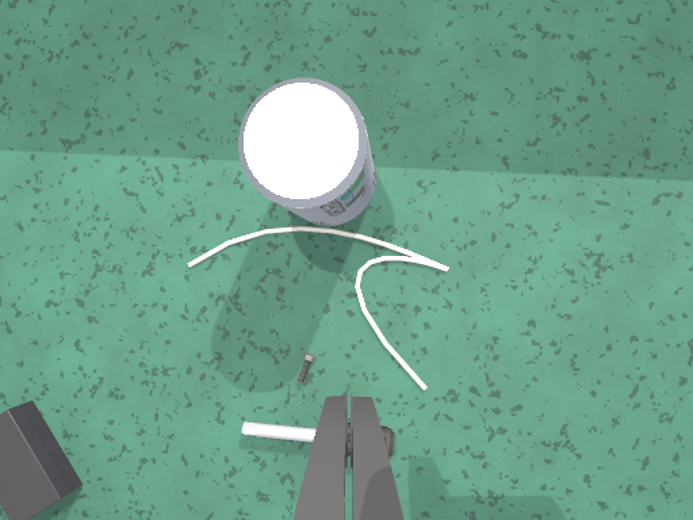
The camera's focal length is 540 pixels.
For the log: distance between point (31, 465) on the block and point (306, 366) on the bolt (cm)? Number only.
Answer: 20.4
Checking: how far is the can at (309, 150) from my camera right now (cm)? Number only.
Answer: 26.9
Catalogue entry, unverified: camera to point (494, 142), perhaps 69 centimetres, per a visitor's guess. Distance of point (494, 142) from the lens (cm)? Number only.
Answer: 38.1
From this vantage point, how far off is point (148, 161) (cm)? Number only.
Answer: 40.4
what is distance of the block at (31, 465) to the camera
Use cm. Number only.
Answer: 37.9
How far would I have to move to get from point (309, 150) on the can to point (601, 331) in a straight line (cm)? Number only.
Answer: 24.3
